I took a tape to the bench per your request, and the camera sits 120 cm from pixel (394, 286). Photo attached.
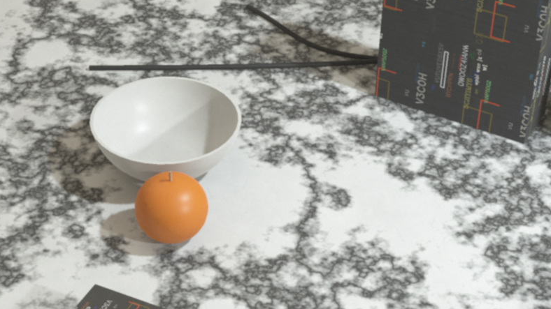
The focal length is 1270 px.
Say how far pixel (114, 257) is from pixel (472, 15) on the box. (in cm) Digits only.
45
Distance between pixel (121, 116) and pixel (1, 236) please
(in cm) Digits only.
19.7
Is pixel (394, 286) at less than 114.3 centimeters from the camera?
No
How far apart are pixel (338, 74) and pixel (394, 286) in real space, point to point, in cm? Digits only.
36.4
